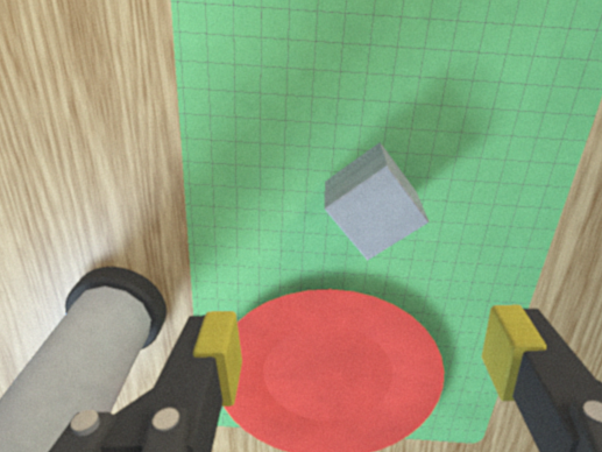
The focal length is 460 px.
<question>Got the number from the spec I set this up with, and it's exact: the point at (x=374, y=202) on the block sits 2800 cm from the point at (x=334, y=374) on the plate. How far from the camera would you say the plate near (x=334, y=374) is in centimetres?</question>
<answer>47.5 cm</answer>
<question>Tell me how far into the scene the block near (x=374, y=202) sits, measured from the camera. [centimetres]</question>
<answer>32.8 cm</answer>
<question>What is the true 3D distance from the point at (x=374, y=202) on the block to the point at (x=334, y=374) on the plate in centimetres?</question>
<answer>That 2800 cm doesn't fit this picture. I'd estimate 22.5 cm.</answer>
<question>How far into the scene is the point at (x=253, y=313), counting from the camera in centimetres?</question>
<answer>43.1 cm</answer>
